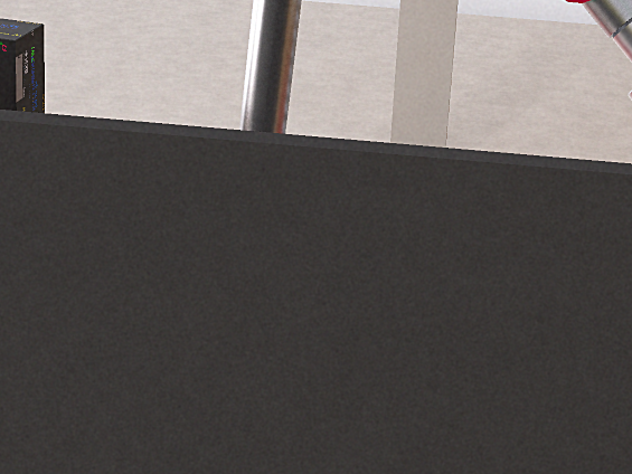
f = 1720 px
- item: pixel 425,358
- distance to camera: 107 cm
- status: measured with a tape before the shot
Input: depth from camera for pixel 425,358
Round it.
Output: 107 cm, going by the figure you gave.
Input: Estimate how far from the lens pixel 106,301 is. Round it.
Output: The depth is 108 cm.
